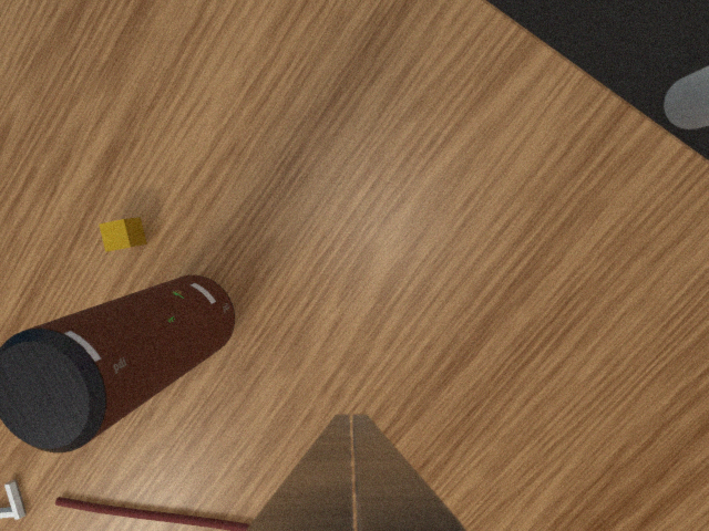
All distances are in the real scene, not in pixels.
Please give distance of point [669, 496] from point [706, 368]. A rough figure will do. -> 3 inches
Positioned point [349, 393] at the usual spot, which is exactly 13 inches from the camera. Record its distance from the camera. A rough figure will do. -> 13 inches
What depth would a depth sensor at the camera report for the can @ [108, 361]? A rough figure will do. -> 8 inches
